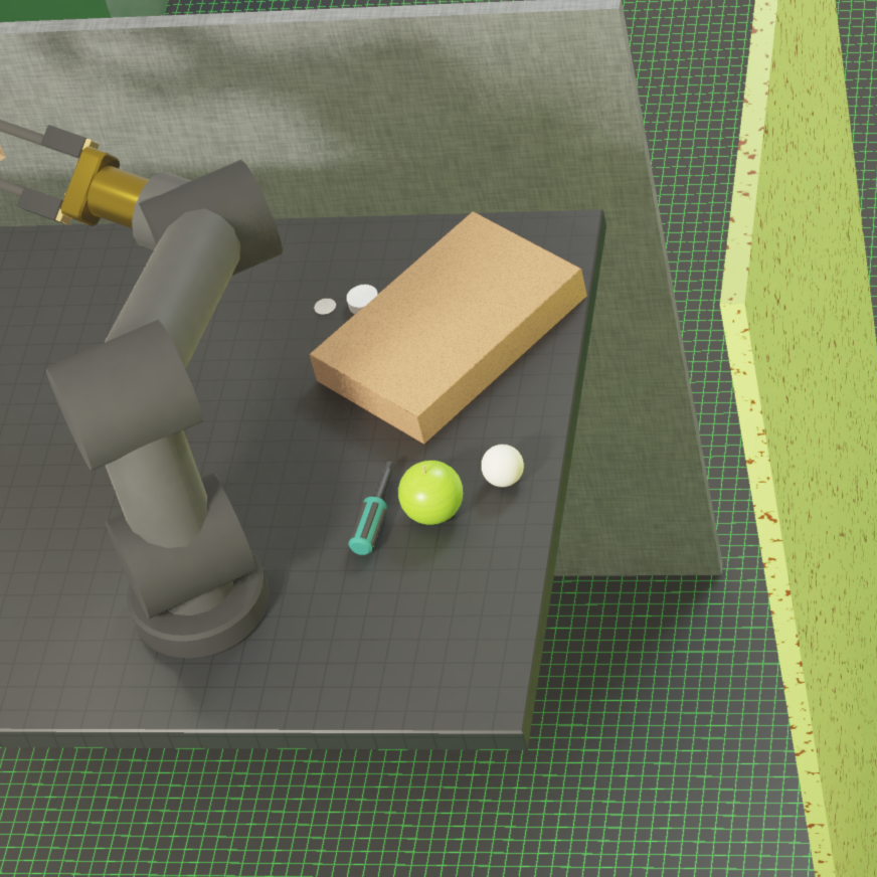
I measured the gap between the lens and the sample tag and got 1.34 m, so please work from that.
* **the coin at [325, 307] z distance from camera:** 3.67 m
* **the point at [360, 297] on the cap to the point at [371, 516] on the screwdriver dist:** 0.33 m
